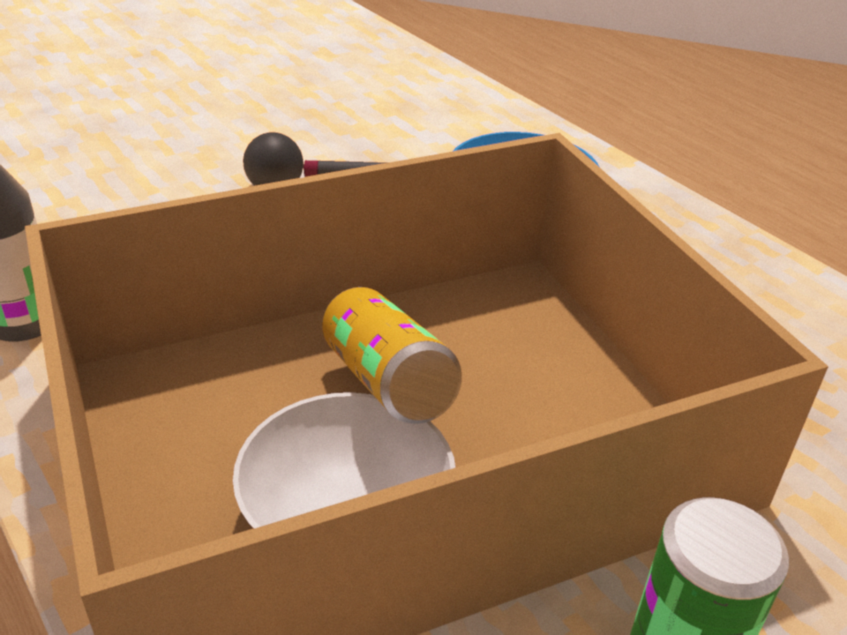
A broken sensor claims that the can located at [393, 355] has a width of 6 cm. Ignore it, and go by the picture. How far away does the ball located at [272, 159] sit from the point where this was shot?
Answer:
82 cm.
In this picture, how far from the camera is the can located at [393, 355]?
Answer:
53 cm.
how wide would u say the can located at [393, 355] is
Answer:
5 cm.
